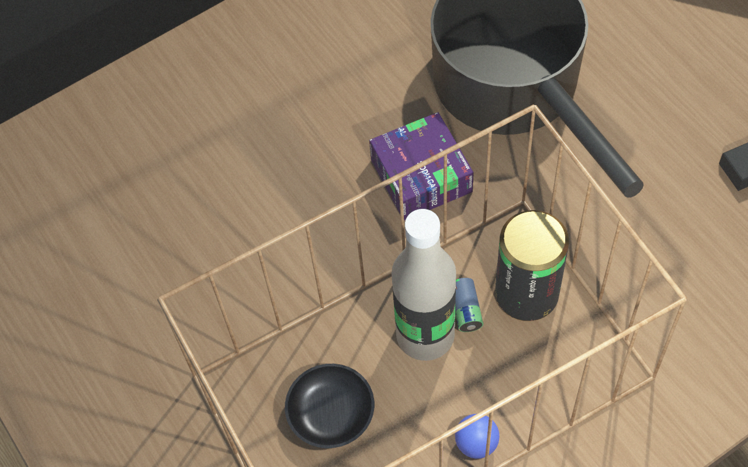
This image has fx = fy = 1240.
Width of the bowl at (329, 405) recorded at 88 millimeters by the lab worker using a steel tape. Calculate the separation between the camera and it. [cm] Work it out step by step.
Real size ≈ 8.8 cm, as given
Opposite edges: (284, 405), (374, 405)
Apparent size = 374 − 284 = 90 px
Distance from the camera = focal length × real size / apparent size = 1240 × 8.8 / 90 = 121.2 cm
